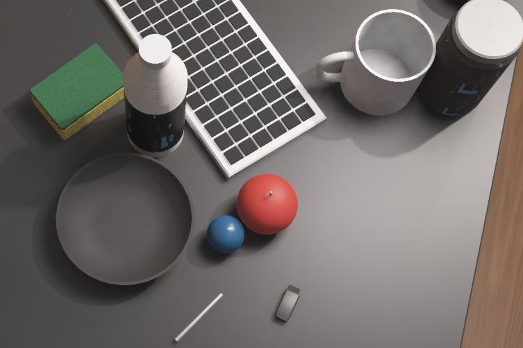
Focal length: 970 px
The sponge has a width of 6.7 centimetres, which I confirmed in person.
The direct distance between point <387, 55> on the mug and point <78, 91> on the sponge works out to 35.4 centimetres.
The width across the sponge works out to 6.7 centimetres.
